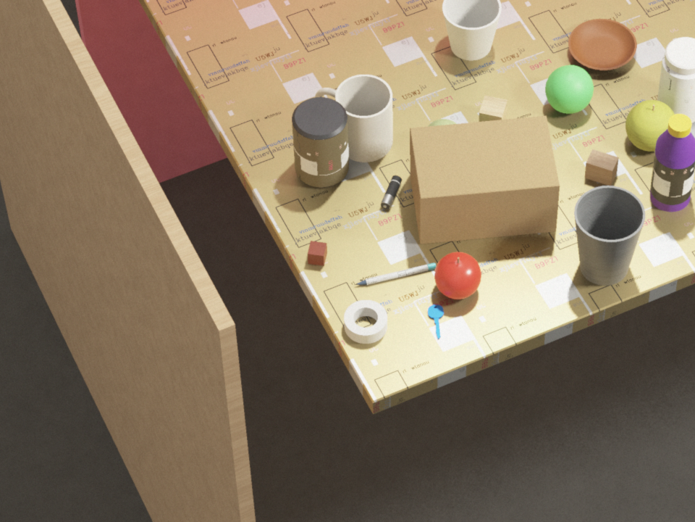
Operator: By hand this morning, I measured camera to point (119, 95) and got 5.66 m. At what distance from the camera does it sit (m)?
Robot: 5.66 m
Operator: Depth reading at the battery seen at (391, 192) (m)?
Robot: 4.42 m
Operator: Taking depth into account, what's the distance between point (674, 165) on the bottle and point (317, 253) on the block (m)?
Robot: 0.66 m
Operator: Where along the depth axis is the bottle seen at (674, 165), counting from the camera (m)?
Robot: 4.29 m
